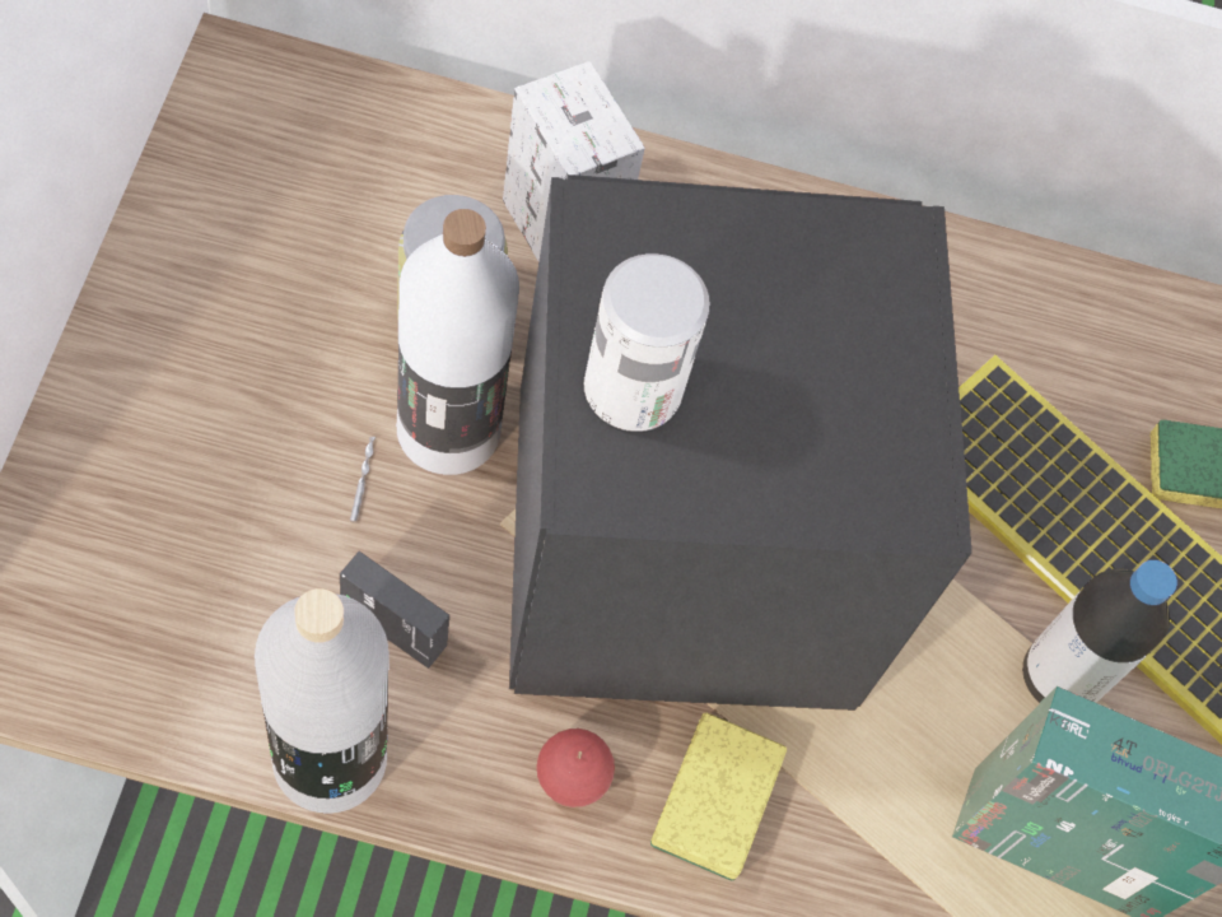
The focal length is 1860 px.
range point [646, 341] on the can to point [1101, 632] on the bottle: 48.1 cm.
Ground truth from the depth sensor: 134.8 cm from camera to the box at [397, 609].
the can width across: 6 cm.
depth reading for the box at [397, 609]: 134.8 cm.
